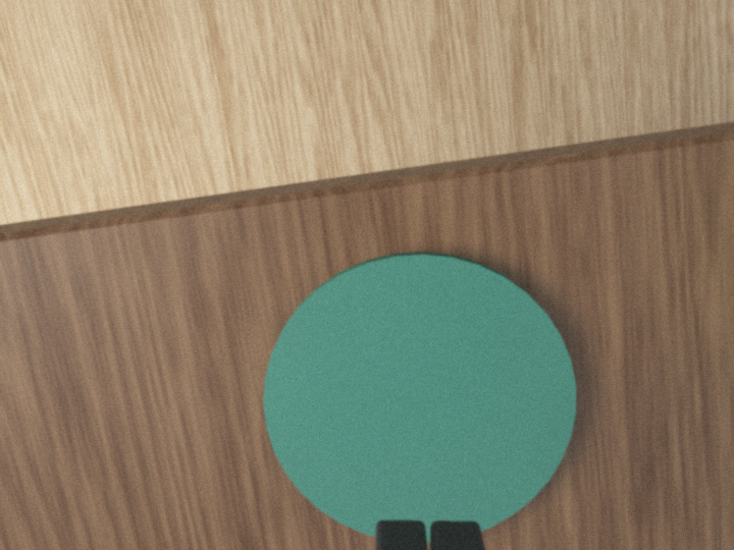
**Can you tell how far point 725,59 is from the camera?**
I'd say 94.7 cm.

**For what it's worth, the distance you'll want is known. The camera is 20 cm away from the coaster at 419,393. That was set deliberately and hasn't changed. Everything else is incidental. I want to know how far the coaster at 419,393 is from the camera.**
20 cm.

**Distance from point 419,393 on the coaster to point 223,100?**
Straight line: 92.9 cm.

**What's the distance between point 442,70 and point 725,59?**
41.4 cm

